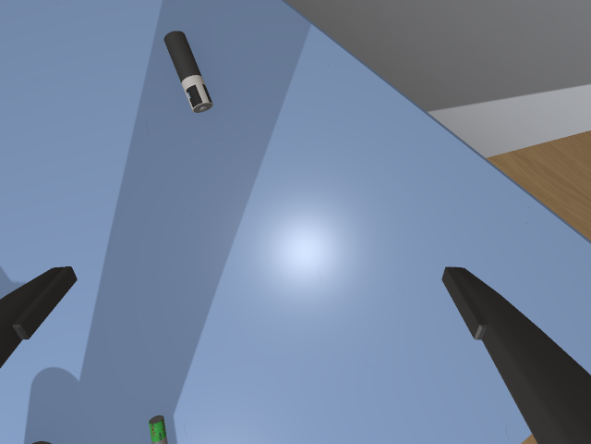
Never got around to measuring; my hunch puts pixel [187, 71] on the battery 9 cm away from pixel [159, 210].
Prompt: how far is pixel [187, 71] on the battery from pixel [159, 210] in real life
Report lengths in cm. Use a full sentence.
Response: Taking depth into account, pixel [187, 71] on the battery and pixel [159, 210] are 9.6 cm apart.

